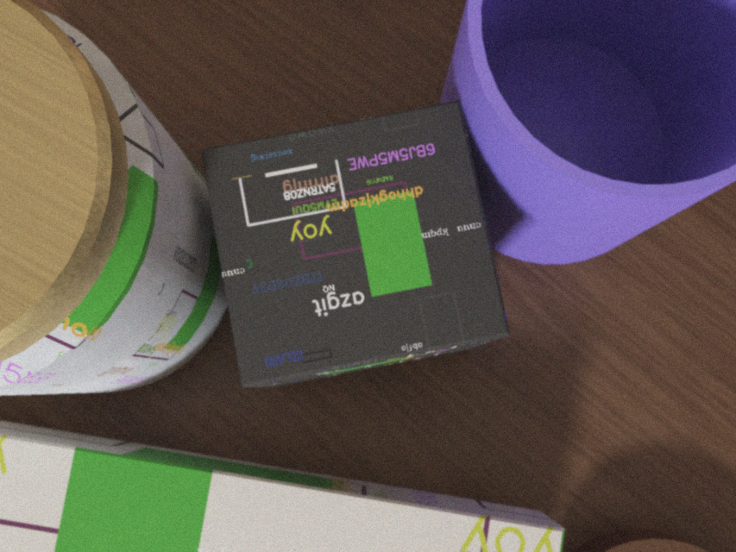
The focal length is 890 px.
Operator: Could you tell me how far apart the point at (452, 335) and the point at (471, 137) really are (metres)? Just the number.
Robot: 0.051
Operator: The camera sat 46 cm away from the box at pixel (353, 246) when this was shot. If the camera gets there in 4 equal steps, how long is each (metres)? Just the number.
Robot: 0.115
